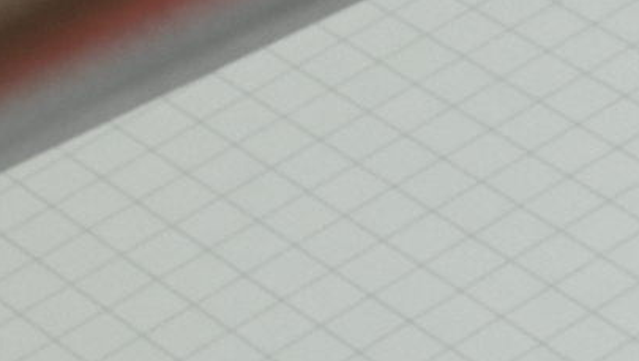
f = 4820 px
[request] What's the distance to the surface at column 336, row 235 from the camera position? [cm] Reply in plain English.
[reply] 125.3 cm or so.
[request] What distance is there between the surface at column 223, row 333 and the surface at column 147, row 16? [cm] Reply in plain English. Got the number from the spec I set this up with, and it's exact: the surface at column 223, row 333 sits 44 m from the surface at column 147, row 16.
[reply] It looks closer to 44.2 cm, so I'd double-check that 44 m.
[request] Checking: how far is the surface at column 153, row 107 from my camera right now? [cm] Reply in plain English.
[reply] The depth is 131.6 cm.
